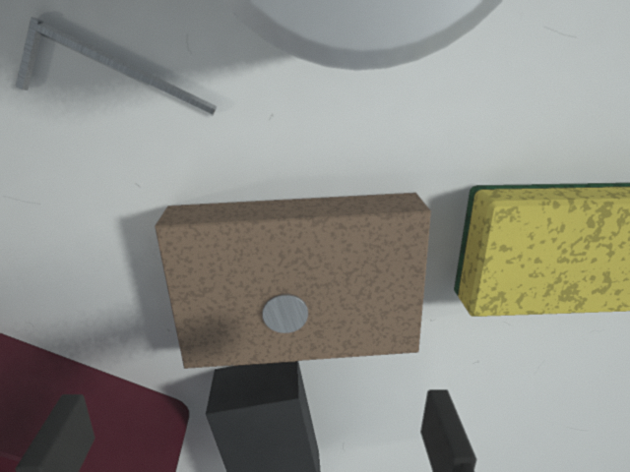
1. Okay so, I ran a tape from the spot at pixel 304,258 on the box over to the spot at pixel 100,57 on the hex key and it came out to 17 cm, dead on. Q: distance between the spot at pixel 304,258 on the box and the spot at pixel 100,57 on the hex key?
17 cm
